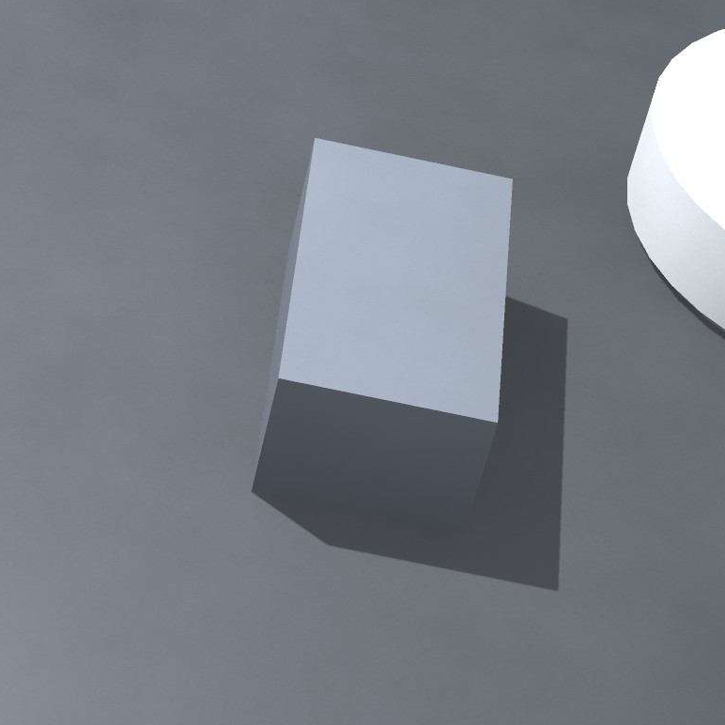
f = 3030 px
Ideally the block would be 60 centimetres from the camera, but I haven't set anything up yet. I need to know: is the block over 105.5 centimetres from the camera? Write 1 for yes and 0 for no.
0
